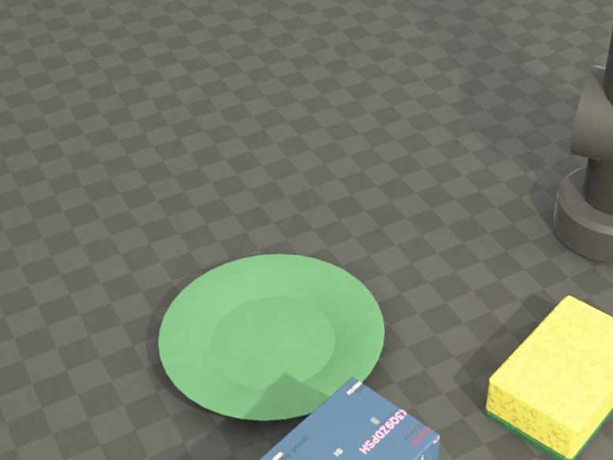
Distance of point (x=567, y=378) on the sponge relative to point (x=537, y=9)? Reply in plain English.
My estimate is 20.9 inches.
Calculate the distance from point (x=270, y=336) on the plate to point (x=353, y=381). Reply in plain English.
About 4.9 inches, straight-line.
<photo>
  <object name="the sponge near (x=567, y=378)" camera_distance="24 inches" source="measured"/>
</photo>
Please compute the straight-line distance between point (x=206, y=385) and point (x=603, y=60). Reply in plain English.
It comes to 21 inches.
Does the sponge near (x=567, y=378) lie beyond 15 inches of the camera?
yes
